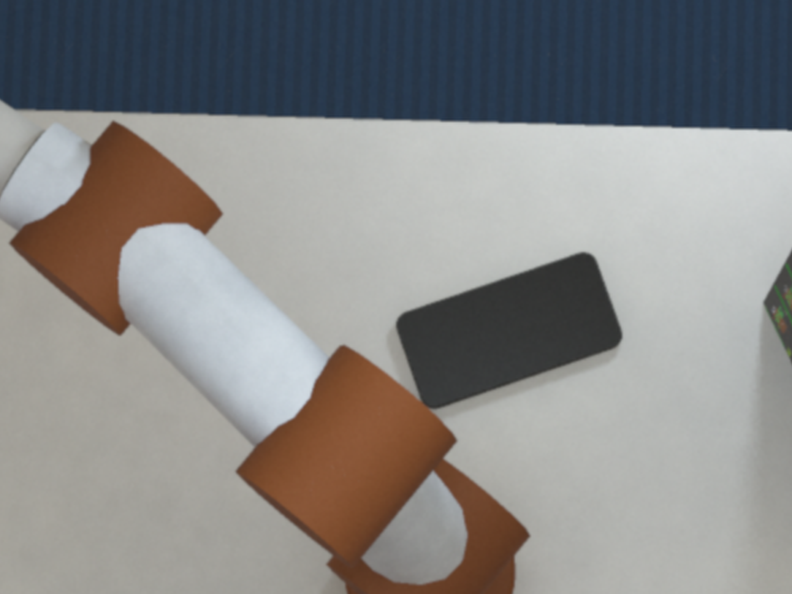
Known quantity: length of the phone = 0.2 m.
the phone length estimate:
0.2 m.
